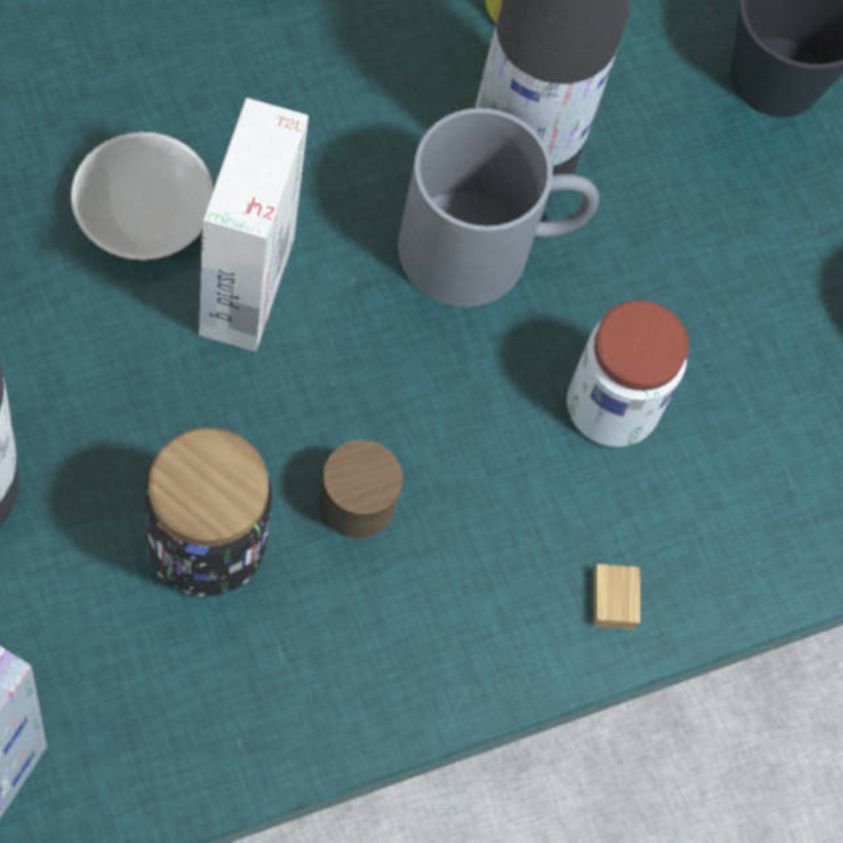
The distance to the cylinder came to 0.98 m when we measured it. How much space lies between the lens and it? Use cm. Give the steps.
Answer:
Depth ~ 98.0 cm (as stated)
So the depth is 98.0 cm.
